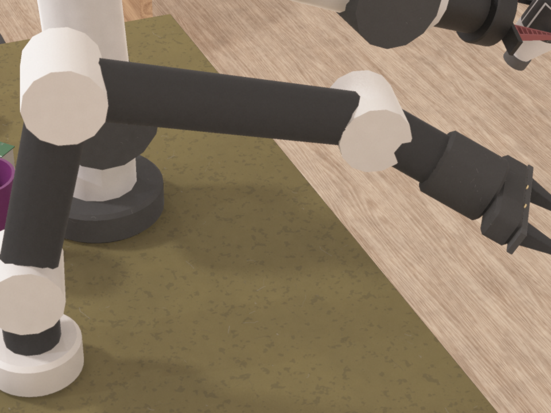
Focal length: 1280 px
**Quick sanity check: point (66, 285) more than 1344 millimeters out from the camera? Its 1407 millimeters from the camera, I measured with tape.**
yes

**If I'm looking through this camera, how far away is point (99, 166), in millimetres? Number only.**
1419

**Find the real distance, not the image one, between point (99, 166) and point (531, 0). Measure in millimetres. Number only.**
627

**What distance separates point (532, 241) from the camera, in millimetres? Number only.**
1273

